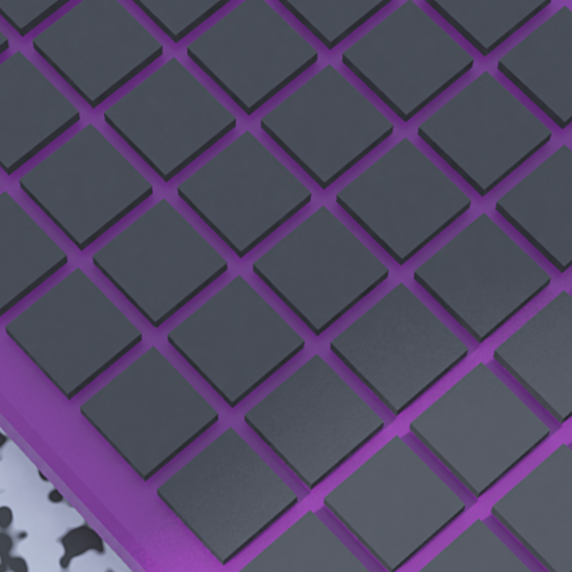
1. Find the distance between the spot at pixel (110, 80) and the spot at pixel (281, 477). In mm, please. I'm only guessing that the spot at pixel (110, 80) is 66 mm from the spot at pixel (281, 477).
77 millimeters.
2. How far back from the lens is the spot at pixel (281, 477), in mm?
395 millimeters.
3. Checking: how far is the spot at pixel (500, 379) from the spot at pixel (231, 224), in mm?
52 millimeters.
